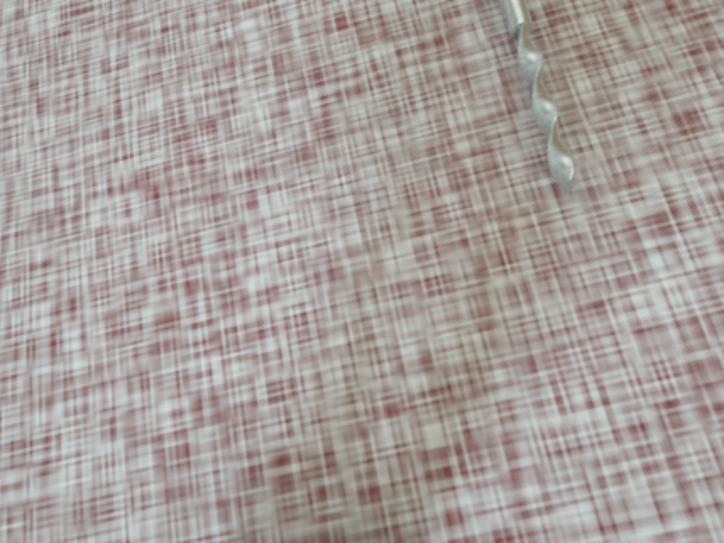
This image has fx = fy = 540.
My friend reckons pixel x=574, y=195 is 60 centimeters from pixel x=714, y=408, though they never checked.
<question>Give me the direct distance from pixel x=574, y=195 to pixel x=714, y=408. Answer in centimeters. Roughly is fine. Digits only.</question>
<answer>6</answer>
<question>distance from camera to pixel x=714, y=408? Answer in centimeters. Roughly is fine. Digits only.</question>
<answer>11</answer>
